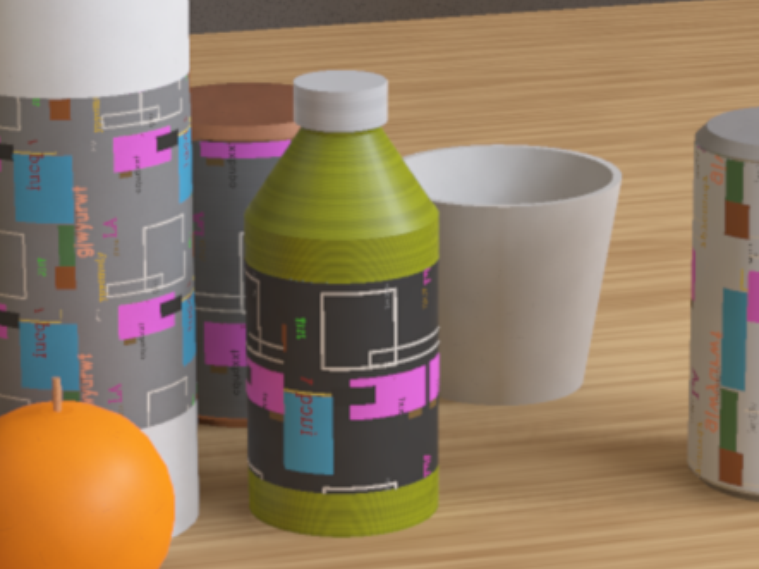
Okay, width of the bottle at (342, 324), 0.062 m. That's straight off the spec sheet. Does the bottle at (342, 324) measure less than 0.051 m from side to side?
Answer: no
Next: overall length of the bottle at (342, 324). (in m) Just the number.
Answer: 0.15
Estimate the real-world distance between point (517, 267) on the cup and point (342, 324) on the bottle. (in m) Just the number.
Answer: 0.139
